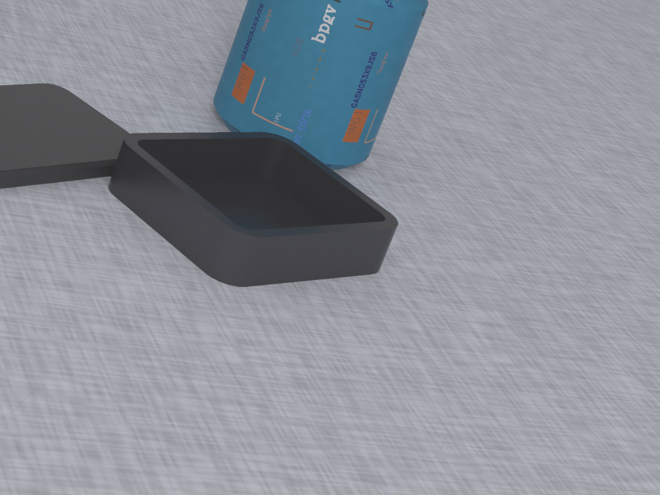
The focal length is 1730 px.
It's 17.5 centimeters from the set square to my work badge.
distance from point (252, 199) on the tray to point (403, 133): 18.5 centimeters
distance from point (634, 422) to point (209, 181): 21.4 centimeters
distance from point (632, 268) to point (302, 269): 22.7 centimeters
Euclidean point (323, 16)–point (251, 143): 7.1 centimeters
